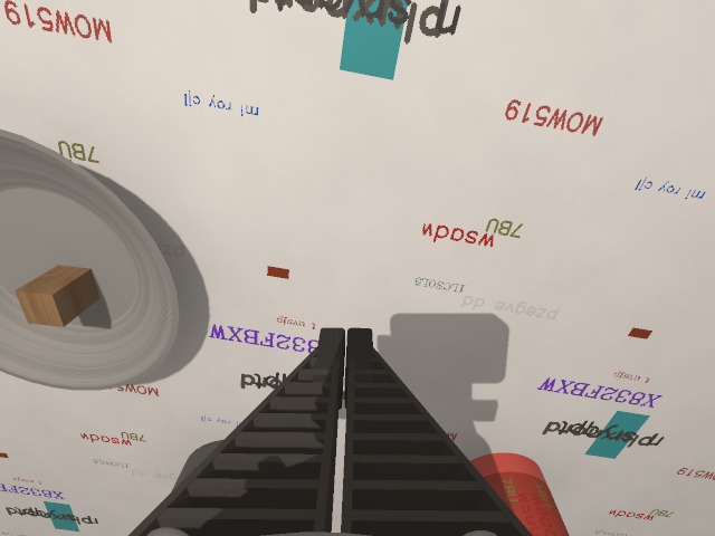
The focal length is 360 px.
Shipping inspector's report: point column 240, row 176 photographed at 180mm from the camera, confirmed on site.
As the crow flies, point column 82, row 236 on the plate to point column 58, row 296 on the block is 34mm.
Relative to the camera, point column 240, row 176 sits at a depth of 180mm.
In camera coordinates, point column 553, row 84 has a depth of 155mm.
